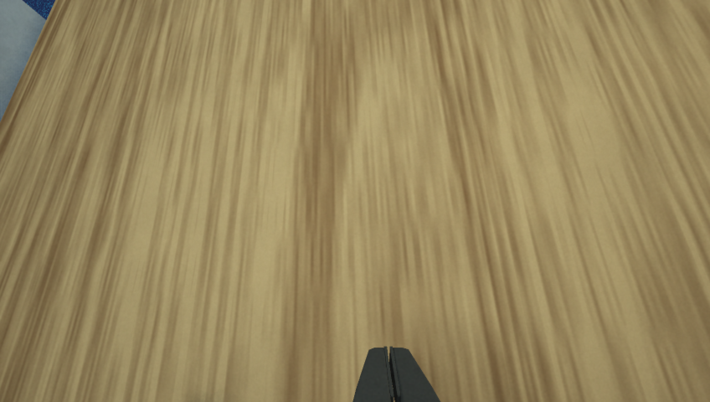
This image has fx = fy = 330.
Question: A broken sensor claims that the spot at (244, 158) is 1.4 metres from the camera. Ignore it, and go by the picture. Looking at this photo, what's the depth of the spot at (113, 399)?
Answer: 0.175 metres.

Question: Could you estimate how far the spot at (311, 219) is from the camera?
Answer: 0.192 metres.

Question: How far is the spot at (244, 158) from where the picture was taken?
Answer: 0.218 metres.

